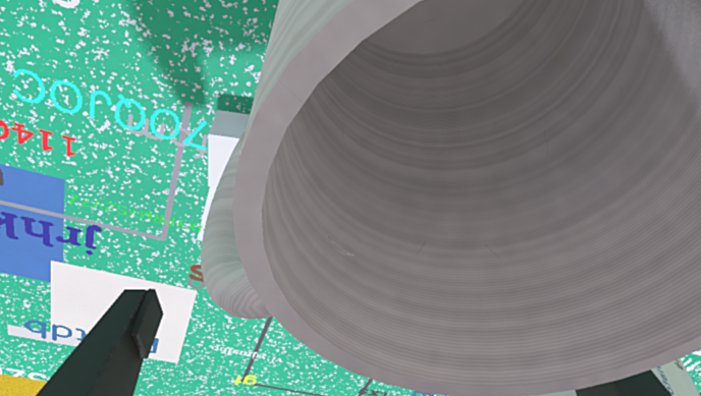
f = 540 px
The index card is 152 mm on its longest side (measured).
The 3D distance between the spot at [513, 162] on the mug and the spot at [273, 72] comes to 77 mm.
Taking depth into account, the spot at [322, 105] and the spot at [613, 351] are 67 mm apart.
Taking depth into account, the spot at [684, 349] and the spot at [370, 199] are 55 mm apart.
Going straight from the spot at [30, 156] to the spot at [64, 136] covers 17 mm.
